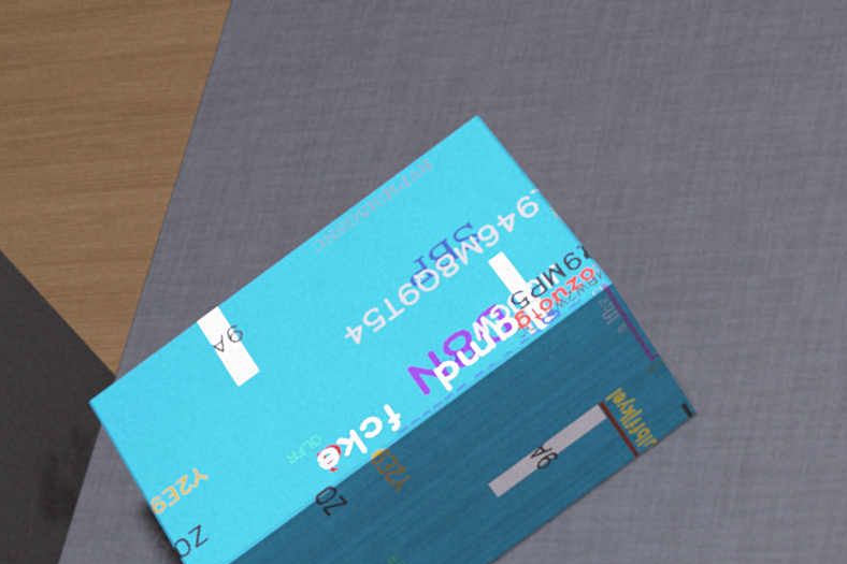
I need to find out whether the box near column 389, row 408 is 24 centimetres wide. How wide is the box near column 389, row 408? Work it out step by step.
Distance from the camera ≈ 79.0 cm
Opposite edges: (183, 562), (592, 259)
Size in pixels = √((592 − 183)² + (562 − 259)²) = 509 px
Focal length ≈ 3020 px
Physical size = distance from the camera × size in pixels ÷ focal length = 79.0 × 509 ÷ 3020 = 13.3 cm
